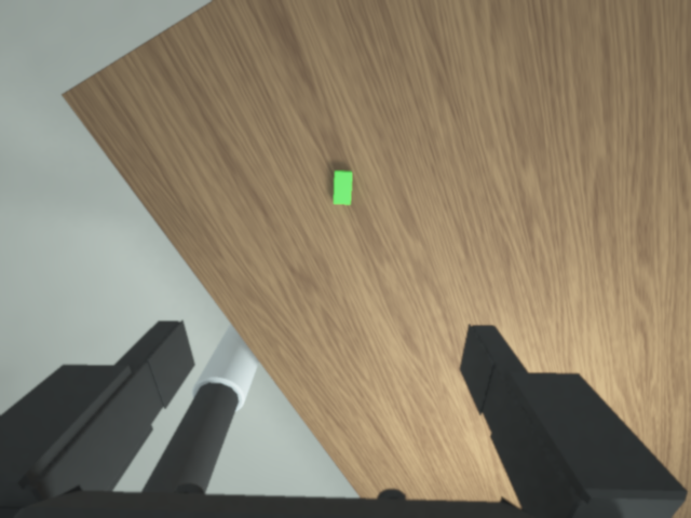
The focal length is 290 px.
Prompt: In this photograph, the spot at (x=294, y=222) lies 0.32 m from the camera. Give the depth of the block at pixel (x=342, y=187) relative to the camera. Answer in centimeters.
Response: 29.6 centimetres

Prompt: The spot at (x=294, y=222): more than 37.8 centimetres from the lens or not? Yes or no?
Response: No

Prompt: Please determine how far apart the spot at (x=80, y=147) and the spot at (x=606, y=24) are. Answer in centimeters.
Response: 123.7 centimetres

